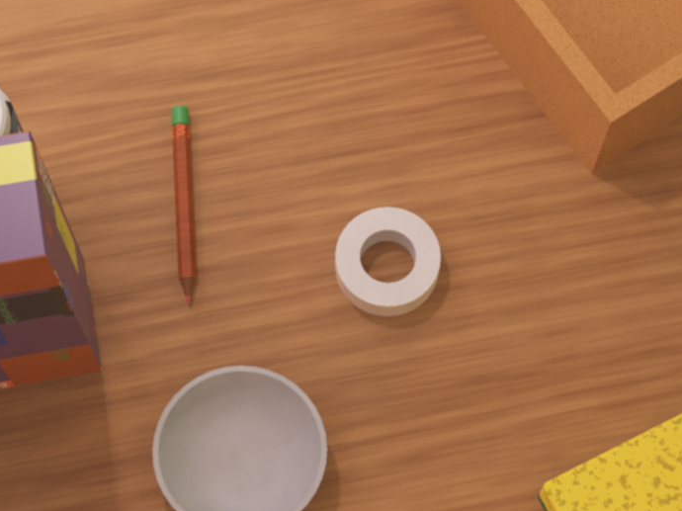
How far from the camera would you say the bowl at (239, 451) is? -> About 94.8 centimetres.
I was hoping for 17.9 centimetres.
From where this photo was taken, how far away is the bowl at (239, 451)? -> It's about 94.8 centimetres away.
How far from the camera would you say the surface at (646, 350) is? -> Roughly 97.2 centimetres from the viewpoint.
